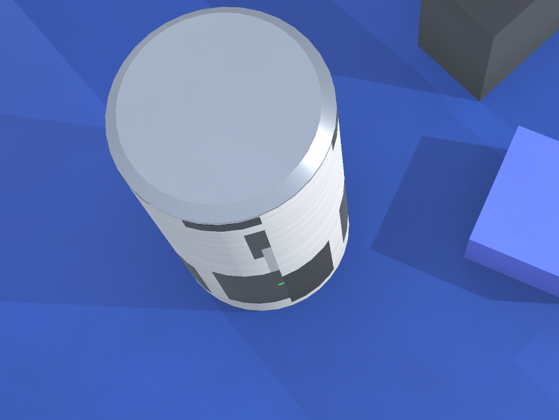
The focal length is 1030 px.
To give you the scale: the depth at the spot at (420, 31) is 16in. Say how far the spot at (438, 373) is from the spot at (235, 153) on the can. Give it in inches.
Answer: Around 5.6in.
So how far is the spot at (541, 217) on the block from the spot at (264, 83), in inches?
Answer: Around 5.2in.
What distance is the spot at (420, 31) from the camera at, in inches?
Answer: 16in.
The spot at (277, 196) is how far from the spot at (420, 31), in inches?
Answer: Around 6.1in.
